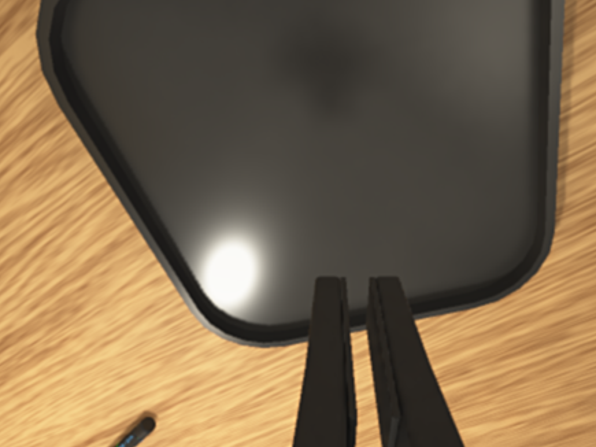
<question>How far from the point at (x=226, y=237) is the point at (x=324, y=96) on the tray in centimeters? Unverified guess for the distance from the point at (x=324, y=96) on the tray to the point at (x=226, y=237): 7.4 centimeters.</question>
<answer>Roughly 9.4 centimeters.</answer>
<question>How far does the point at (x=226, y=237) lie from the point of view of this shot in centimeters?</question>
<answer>Roughly 22.3 centimeters.</answer>
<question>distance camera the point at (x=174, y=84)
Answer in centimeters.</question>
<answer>Roughly 17.8 centimeters.</answer>
